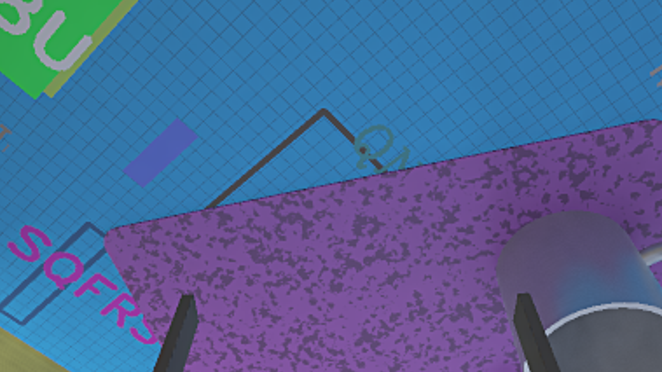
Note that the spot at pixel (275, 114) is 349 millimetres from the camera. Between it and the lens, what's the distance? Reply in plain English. 349 millimetres from the camera.
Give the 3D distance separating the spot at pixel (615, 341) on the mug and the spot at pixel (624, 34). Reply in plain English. I get 192 millimetres.
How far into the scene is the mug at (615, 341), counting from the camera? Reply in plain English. It's 371 millimetres away.
